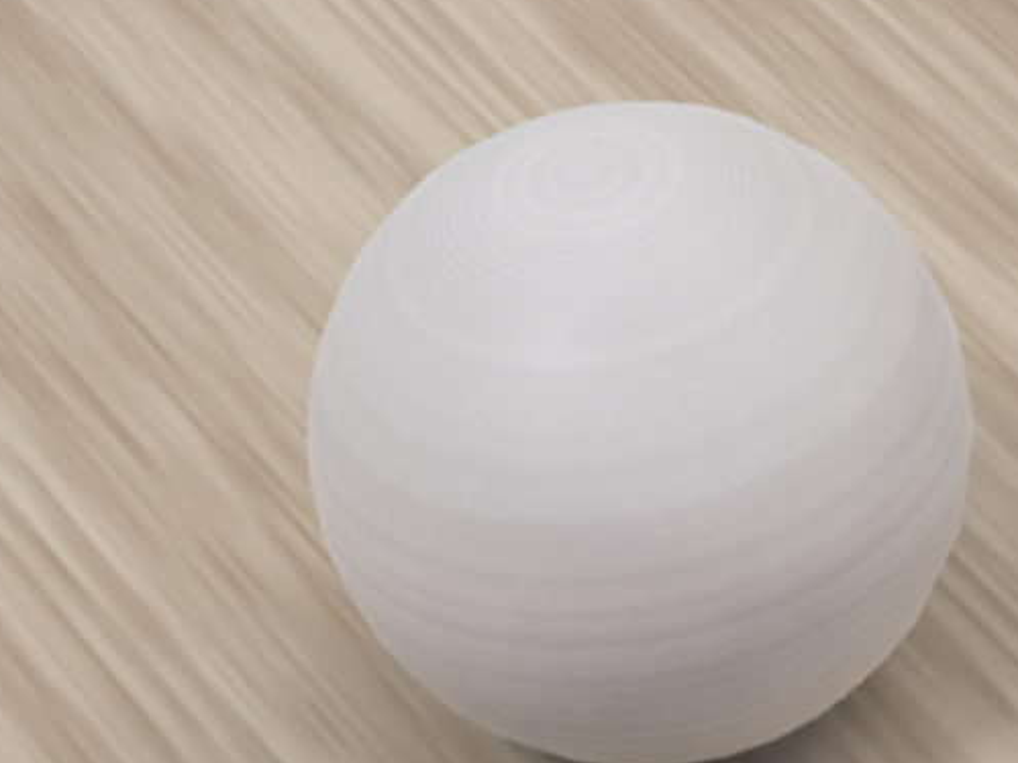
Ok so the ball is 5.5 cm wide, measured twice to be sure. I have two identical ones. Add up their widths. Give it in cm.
11 cm
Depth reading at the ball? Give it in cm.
~53.6 cm
